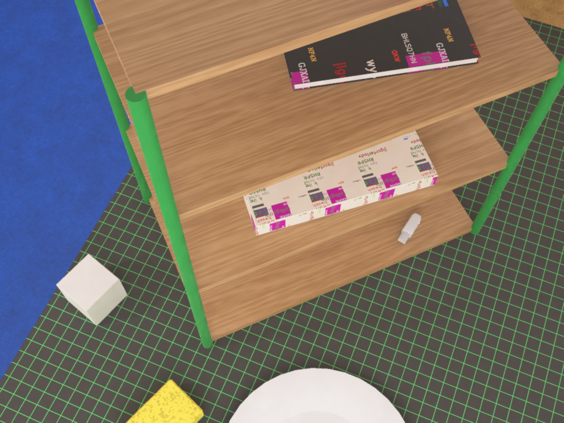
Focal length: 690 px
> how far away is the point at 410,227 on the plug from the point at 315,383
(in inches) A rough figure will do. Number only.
11
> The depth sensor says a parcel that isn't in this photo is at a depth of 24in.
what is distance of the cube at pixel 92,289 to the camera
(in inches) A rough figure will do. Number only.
37
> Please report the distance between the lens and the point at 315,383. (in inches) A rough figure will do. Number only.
36
